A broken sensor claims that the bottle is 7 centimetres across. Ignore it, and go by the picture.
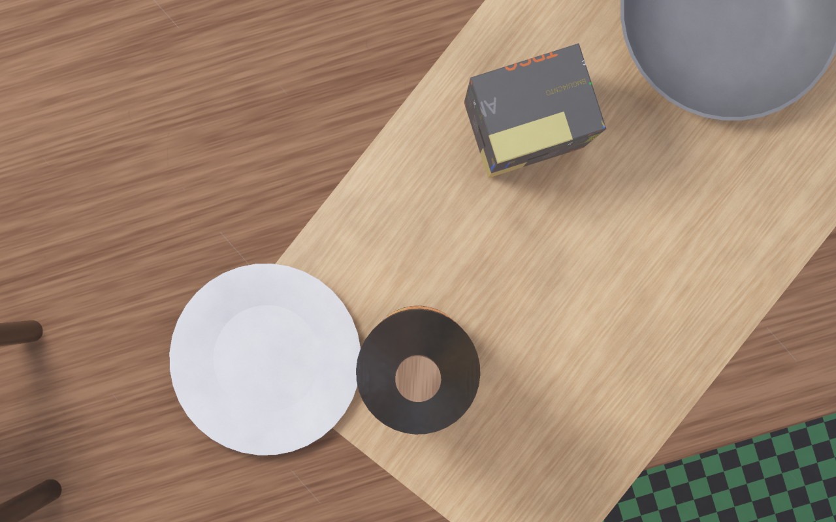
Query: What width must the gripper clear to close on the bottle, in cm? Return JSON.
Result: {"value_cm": 9}
